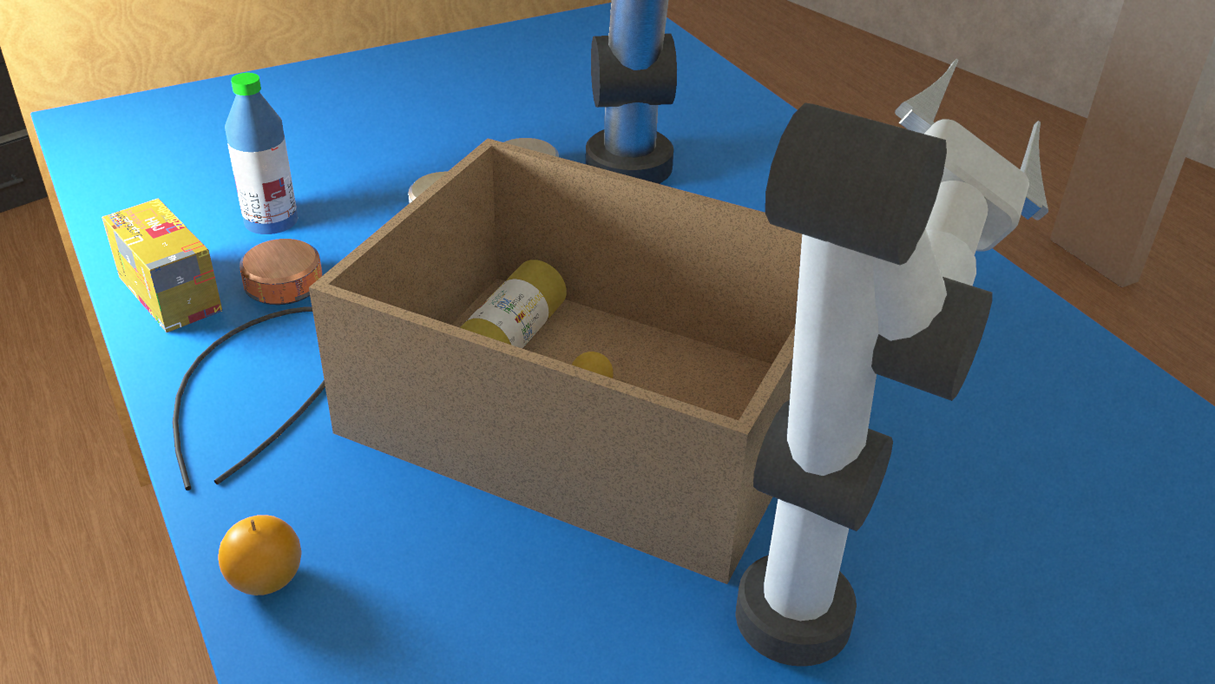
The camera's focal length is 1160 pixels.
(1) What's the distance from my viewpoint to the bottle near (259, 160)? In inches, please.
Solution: ~51.2 inches
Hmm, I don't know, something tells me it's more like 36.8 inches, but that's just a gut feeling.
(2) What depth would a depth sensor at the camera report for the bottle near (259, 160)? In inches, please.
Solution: ~51.2 inches
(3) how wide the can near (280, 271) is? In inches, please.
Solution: ~3.2 inches
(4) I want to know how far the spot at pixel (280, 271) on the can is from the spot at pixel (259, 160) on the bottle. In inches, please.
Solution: ~5.8 inches
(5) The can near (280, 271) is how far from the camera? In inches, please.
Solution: ~48.9 inches
